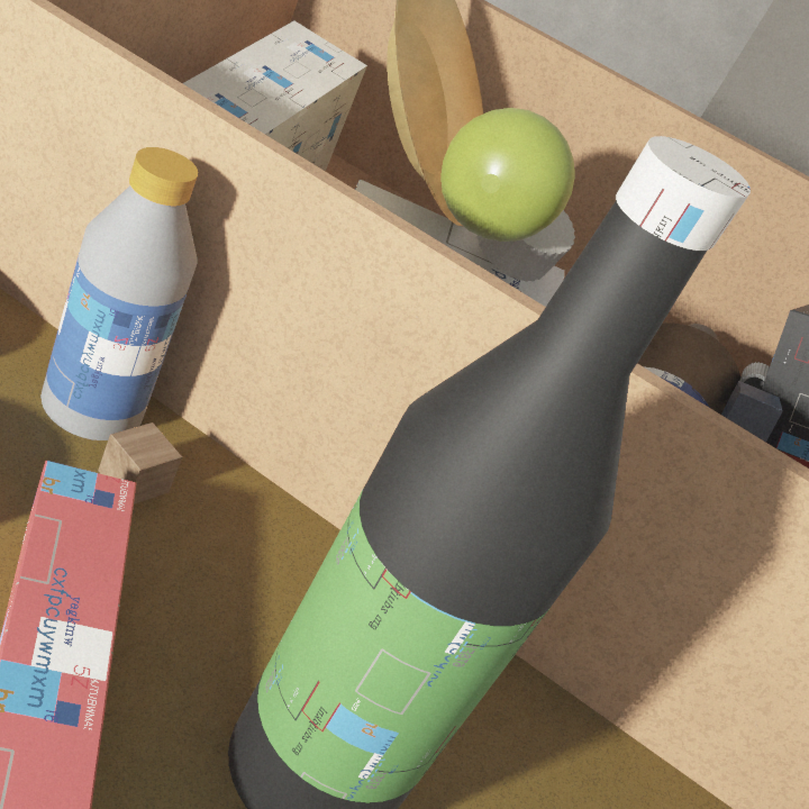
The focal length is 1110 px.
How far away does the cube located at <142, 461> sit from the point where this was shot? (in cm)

Roughly 54.7 centimeters.

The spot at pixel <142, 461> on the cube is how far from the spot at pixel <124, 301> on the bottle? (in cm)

Roughly 7.9 centimeters.

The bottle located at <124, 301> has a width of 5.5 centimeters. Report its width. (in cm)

5.5 centimeters.

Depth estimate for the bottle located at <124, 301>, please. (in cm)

Roughly 53.5 centimeters.

